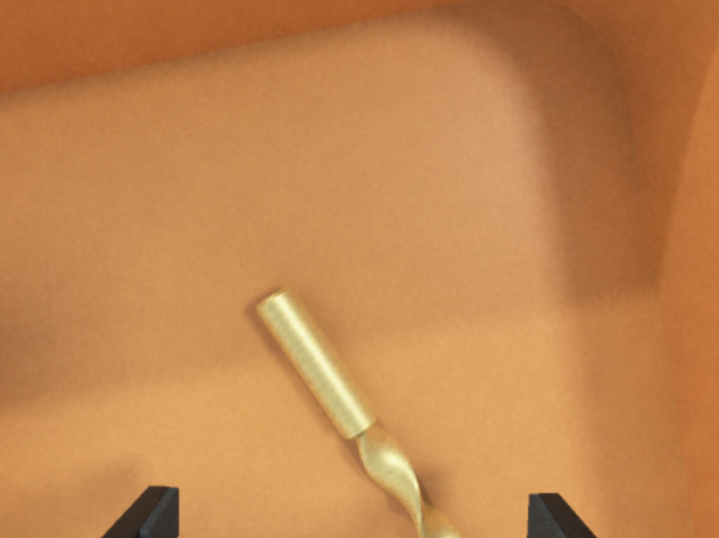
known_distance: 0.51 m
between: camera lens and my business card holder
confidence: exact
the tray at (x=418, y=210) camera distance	0.14 m.
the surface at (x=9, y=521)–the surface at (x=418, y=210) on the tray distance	0.148 m.
